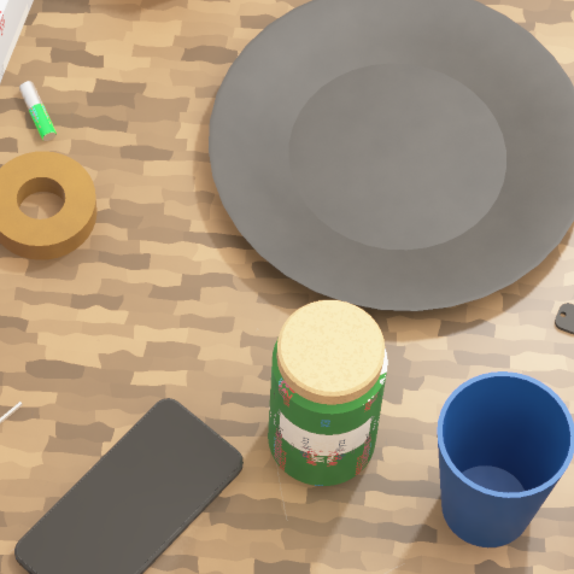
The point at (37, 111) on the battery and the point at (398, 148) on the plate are 0.24 meters apart.
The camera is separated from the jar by 1.31 meters.
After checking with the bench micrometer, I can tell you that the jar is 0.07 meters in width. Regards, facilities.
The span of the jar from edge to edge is 0.07 meters.
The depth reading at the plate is 1.64 meters.
